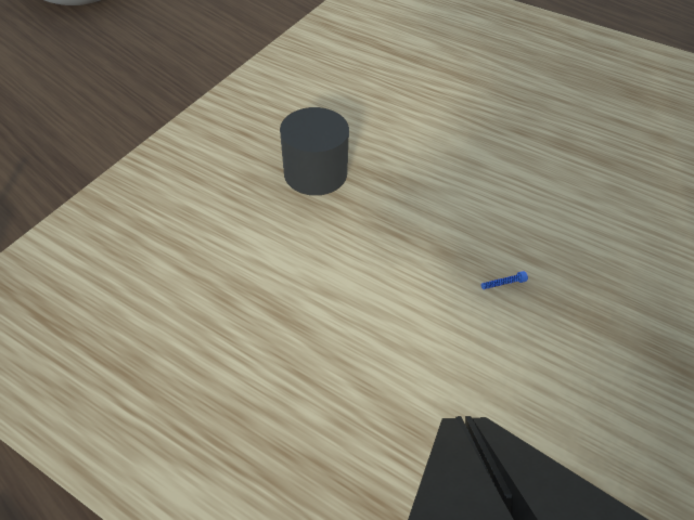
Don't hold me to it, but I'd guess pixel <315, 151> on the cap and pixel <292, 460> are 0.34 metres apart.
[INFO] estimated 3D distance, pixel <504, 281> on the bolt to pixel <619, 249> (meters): 0.061
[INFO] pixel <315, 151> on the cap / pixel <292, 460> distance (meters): 0.127
